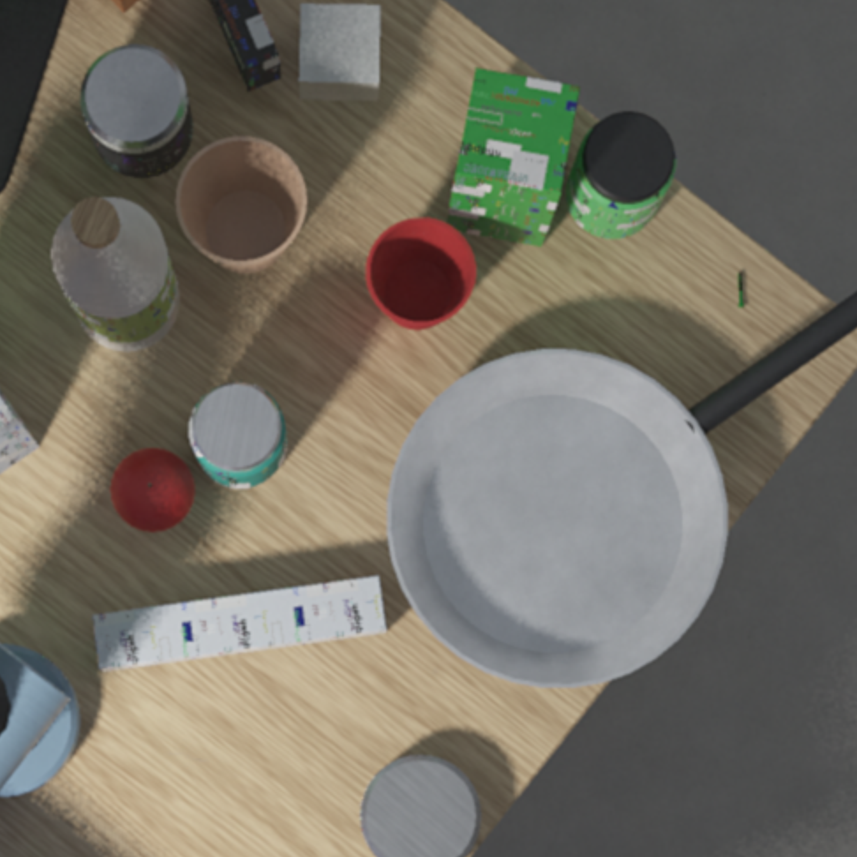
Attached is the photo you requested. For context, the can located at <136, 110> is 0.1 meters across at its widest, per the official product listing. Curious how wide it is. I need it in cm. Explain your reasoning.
Actual size = 10.0 cm, as given
No estimate is needed, so the answer is 10.0 cm.
